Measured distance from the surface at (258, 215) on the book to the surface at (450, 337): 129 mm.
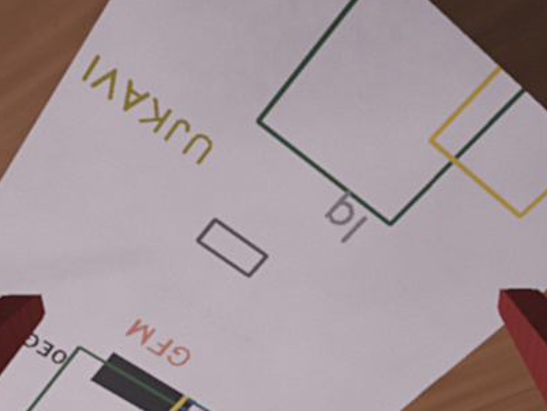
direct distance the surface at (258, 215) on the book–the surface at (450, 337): 129 mm
